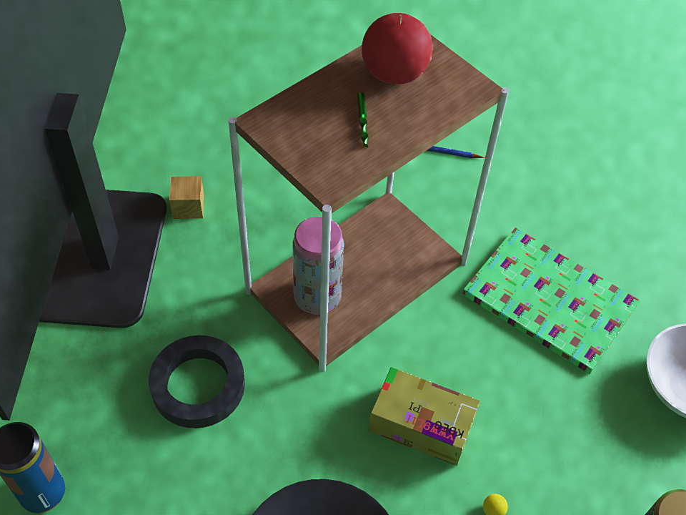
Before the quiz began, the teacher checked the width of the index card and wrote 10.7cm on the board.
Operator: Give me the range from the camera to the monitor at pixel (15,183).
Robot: 93.2cm
